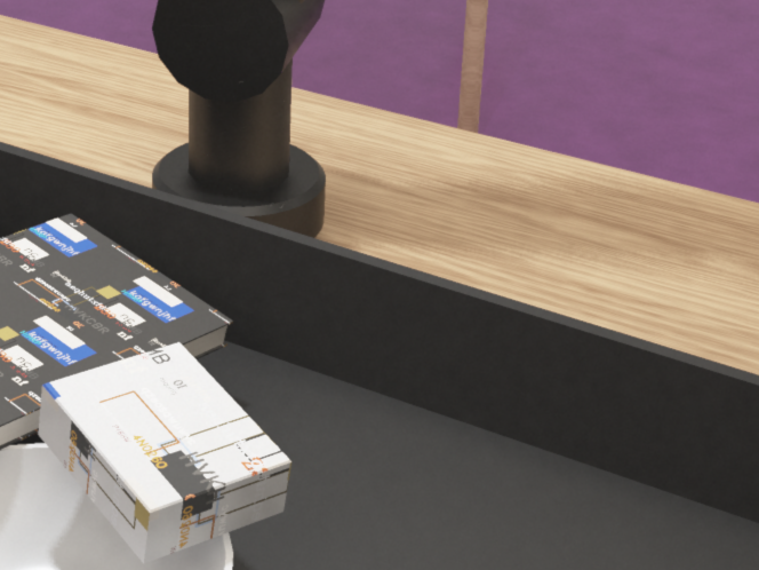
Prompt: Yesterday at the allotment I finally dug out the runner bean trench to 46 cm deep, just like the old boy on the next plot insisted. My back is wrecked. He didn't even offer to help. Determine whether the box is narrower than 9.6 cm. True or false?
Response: True.

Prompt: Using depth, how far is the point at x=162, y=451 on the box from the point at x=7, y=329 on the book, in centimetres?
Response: 14.4

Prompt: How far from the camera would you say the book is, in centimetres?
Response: 94.1

